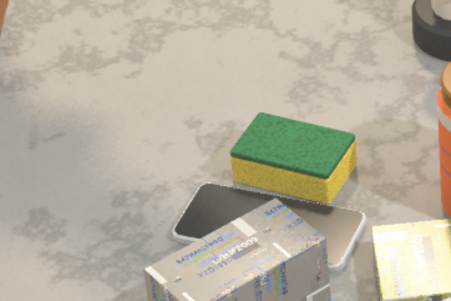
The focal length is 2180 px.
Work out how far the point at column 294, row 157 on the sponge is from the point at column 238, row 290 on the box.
0.21 metres
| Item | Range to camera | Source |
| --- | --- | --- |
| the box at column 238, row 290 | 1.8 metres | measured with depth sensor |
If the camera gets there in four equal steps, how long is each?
0.45 metres
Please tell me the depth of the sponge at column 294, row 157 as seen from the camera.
2 metres
